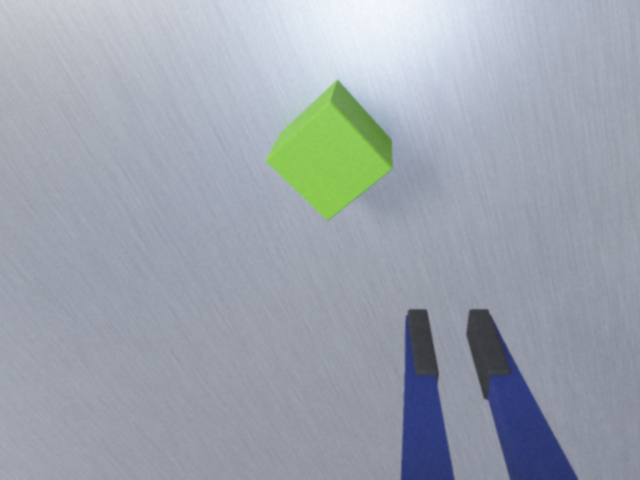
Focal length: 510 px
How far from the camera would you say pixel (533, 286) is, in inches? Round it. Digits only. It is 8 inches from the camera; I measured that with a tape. 8
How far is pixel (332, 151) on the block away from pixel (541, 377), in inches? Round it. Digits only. 6
